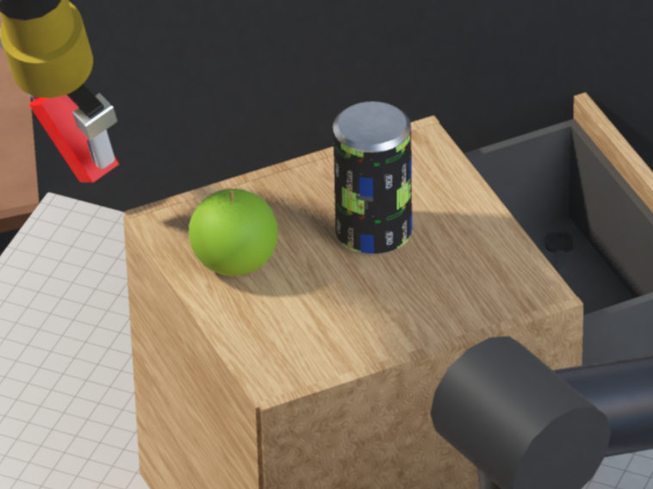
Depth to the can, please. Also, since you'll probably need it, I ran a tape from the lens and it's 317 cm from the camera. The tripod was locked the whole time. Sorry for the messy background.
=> 317 cm
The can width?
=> 6 cm
